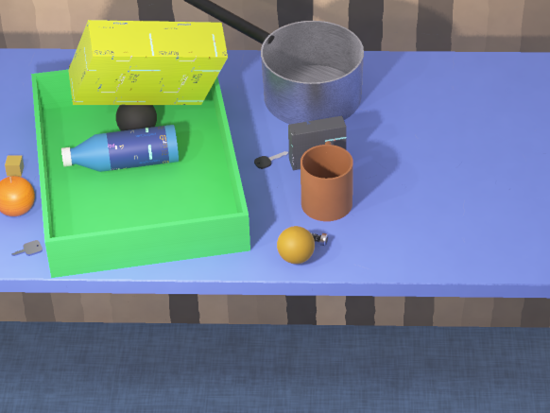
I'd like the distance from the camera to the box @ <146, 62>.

7.7 feet

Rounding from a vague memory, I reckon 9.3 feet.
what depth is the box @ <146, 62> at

7.7 feet

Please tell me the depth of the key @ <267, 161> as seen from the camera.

8.1 feet

